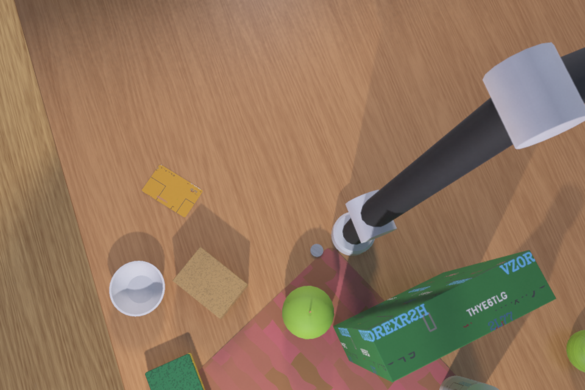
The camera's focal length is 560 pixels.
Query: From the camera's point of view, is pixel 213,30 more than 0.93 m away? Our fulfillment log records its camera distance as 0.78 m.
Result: No
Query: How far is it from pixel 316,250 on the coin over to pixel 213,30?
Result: Around 0.337 m
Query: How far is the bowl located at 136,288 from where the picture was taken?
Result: Around 0.696 m
